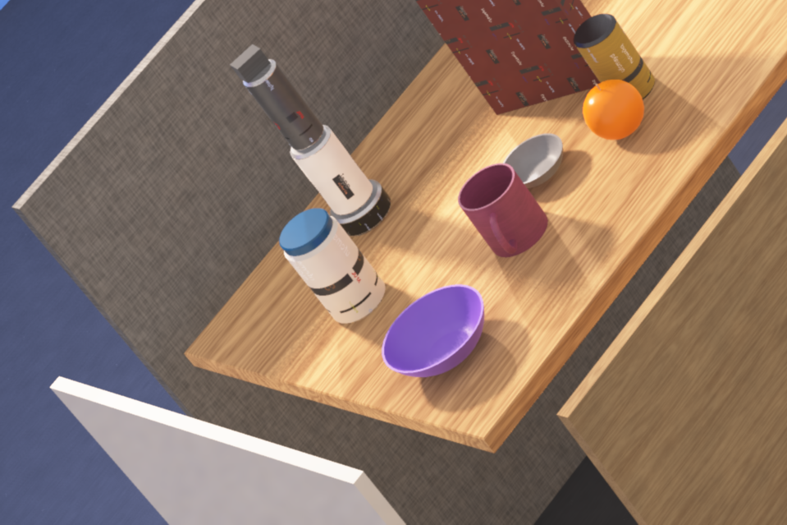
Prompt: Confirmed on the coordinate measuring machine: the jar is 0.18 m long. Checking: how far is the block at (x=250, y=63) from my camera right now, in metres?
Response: About 4.85 m

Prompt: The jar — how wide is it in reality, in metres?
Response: About 0.09 m

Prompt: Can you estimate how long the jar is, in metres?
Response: 0.18 m

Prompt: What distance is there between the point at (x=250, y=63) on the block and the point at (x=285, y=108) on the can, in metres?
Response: About 0.09 m

